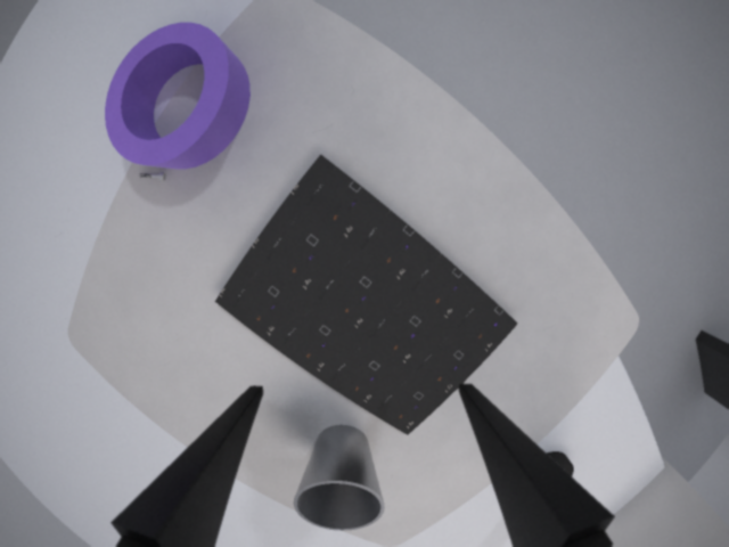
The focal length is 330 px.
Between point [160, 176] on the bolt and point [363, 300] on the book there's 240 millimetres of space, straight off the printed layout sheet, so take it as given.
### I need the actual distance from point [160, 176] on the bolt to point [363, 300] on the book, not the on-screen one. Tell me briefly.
It's 240 millimetres.

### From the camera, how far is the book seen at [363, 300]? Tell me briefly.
Depth: 299 millimetres.

